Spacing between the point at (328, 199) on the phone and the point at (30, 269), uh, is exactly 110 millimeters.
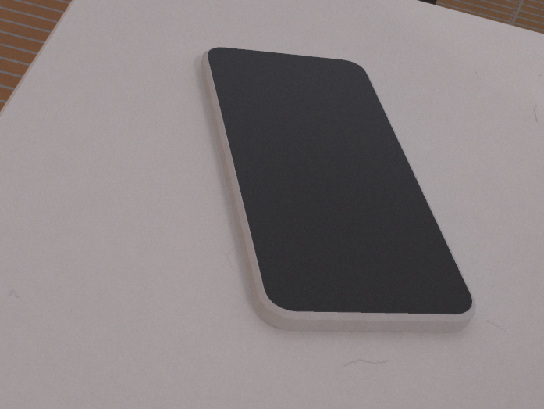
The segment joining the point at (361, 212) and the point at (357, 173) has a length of 24 millimeters.
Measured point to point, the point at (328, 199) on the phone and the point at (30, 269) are 110 millimeters apart.
